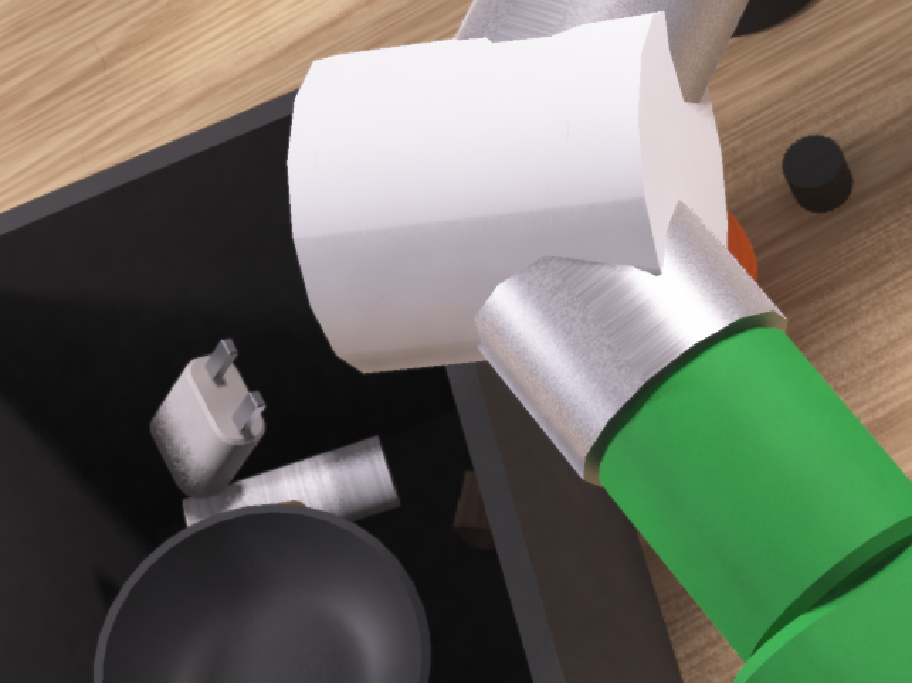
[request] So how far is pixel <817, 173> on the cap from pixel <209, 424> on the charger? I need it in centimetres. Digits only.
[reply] 28.4
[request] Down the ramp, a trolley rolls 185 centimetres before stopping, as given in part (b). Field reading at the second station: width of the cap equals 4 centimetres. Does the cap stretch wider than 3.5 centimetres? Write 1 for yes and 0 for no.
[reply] 1
